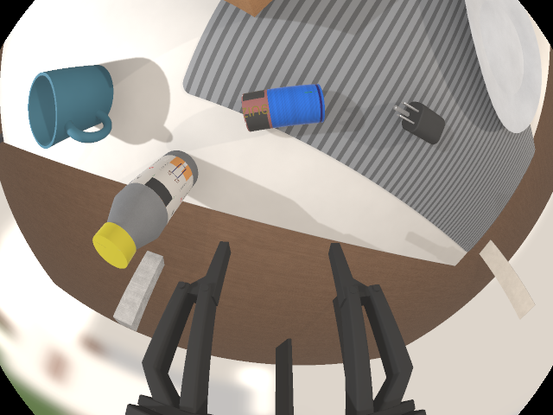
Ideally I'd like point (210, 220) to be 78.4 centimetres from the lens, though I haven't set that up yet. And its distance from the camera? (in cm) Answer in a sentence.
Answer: The camera sees point (210, 220) at a depth of 111.9 centimetres.
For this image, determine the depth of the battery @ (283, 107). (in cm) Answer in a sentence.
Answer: The depth of the battery @ (283, 107) is 13.1 centimetres.
